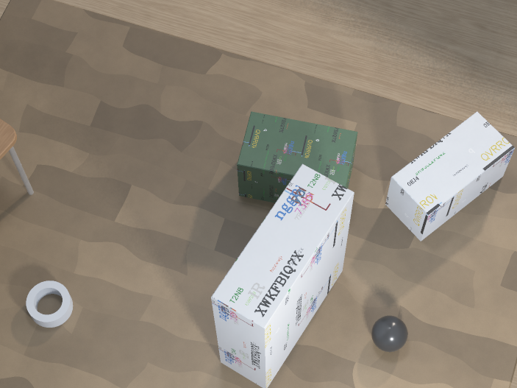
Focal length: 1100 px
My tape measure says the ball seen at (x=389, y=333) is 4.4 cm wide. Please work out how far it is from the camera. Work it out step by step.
True span = 4.4 cm, as given
Endpoints: (371, 333), (407, 333)
Span in the image = 407 - 371 = 36 px
Depth = focal length × true span / span in the image = 1100 × 4.4 / 36 = 134.4 cm
